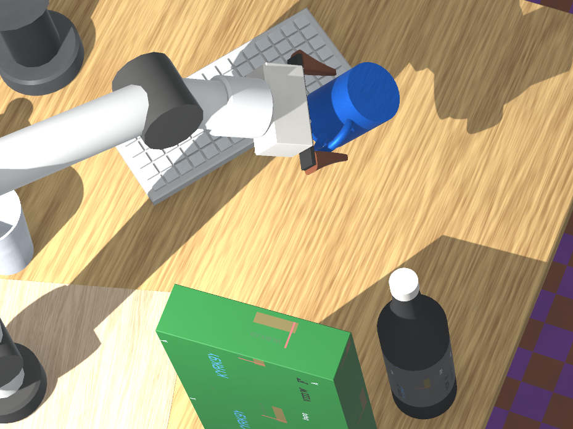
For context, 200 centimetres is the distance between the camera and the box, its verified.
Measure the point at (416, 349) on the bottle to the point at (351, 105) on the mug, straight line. 29 centimetres
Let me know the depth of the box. 200 centimetres
